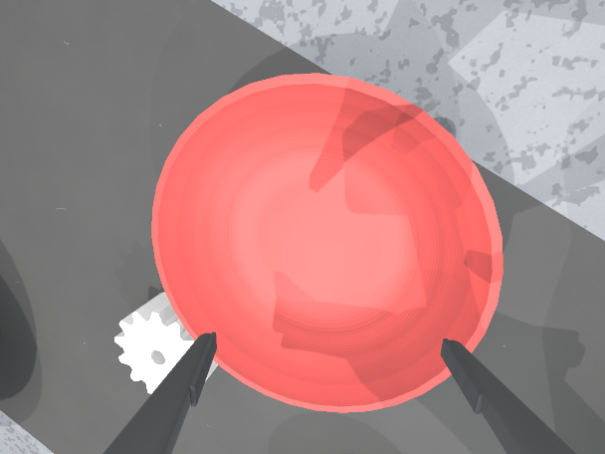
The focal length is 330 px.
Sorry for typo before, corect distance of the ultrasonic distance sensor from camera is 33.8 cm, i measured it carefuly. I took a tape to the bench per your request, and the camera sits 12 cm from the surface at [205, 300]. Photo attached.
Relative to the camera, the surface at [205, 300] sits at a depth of 12 cm.
